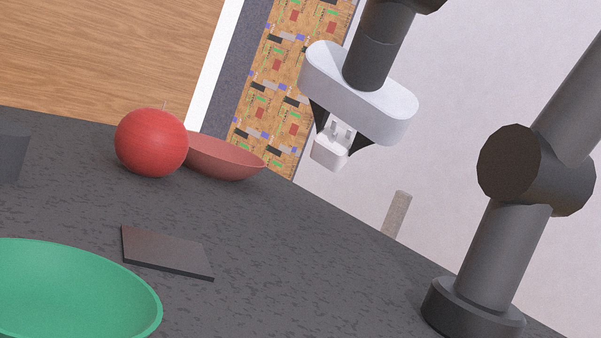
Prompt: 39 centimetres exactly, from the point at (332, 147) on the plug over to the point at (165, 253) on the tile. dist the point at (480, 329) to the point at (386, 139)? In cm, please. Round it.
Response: Straight line: 29 centimetres.

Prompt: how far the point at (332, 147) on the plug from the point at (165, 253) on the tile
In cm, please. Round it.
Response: I get 39 centimetres.

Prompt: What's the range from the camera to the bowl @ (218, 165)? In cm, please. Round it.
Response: The camera is 83 centimetres from the bowl @ (218, 165).

